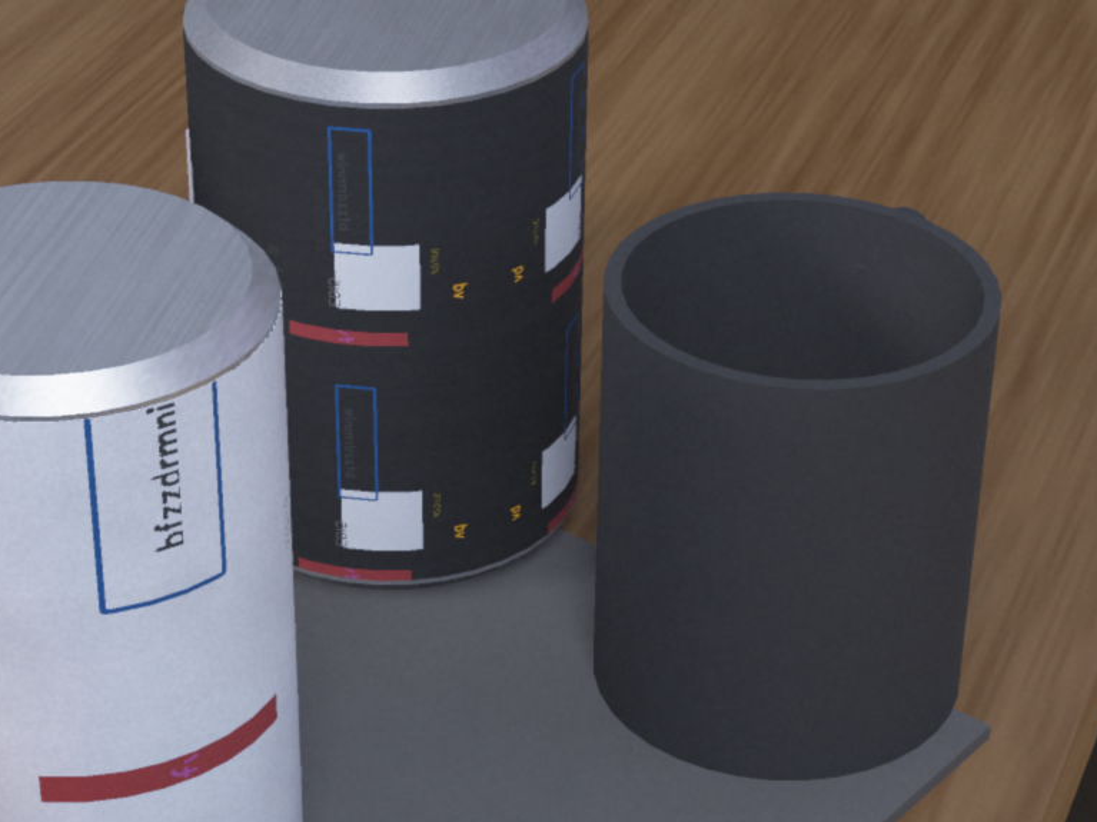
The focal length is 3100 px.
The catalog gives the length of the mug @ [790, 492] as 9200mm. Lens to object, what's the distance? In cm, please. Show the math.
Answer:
9200mm can't be right, so I'll go by the picture.
Real size ≈ 10.6 cm
Edge pixels: (748, 776), (813, 193)
Apparent size = √((813 − 748)² + (776 − 193)²) = 587 px
Depth = focal length × real size / apparent size = 3100 × 10.6 / 587 = 56.0 cm
